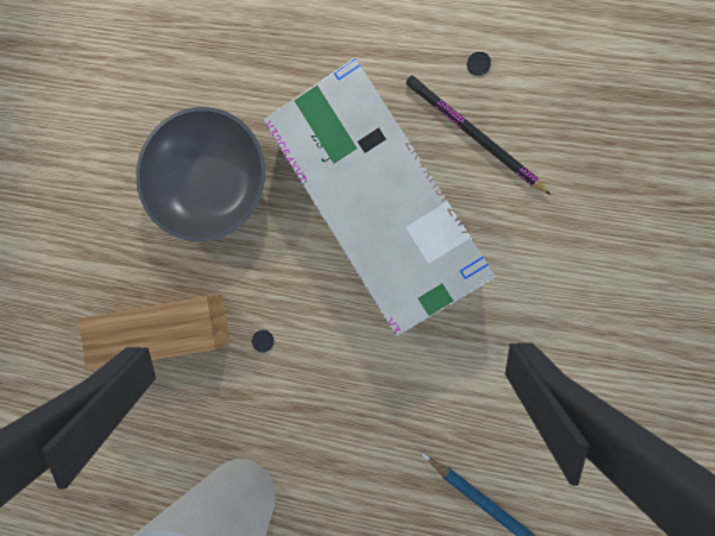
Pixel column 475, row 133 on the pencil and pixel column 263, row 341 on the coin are 23.6 cm apart.
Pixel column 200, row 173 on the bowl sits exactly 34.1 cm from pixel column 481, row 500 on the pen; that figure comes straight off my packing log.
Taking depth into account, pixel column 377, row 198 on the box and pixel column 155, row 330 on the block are 19.8 cm apart.
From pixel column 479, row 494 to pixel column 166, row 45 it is 44.7 cm.
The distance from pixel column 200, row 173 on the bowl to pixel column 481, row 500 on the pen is 34.1 cm.
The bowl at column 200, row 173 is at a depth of 30.8 cm.
